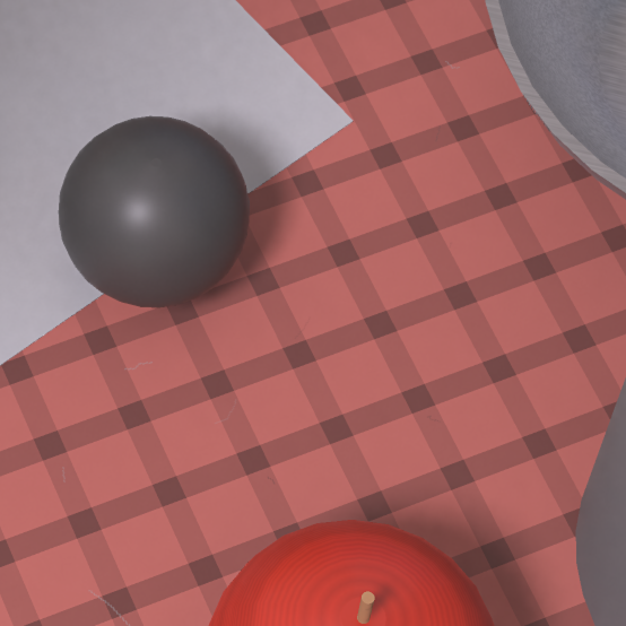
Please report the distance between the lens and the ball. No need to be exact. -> about 0.62 metres
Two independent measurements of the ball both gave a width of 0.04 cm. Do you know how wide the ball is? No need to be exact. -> That 0.04 cm doesn't fit this picture. I'd estimate 0.04 metres.
